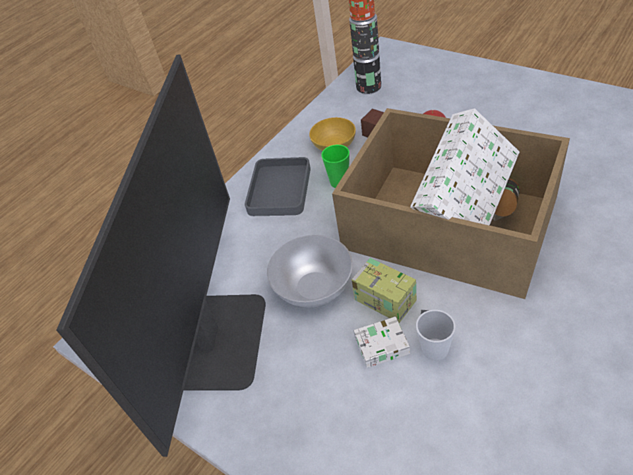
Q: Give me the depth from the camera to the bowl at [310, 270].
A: About 49.7 inches.
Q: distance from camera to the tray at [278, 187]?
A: About 57.7 inches.
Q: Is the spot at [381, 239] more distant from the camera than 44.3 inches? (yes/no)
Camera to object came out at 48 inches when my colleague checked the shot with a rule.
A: Yes.
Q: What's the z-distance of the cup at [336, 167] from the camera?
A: About 54.4 inches.
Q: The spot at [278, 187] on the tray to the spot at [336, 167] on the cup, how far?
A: About 6.9 inches.
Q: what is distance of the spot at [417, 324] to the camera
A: About 41.4 inches.
